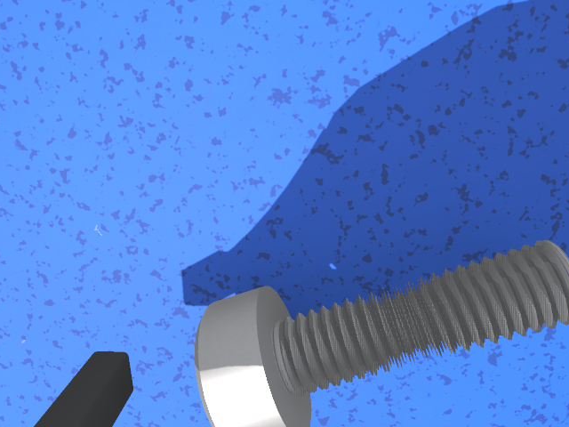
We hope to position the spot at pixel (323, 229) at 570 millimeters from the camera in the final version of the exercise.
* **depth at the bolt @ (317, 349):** 102 millimeters
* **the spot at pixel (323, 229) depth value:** 120 millimeters
